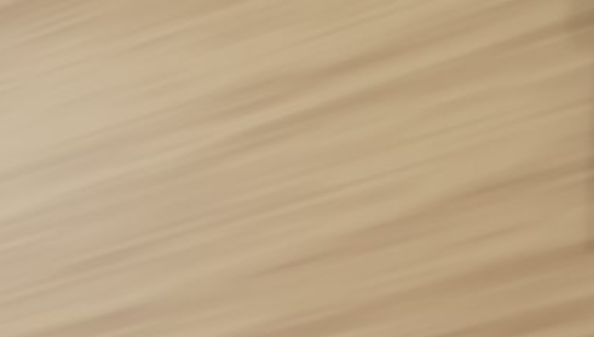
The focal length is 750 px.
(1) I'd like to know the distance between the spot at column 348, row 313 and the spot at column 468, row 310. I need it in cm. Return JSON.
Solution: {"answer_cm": 3.6}
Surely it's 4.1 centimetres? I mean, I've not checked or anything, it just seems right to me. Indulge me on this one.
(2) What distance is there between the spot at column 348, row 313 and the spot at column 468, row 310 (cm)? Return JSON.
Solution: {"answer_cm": 3.6}
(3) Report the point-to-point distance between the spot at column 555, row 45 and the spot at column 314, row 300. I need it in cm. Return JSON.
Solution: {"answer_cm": 10.8}
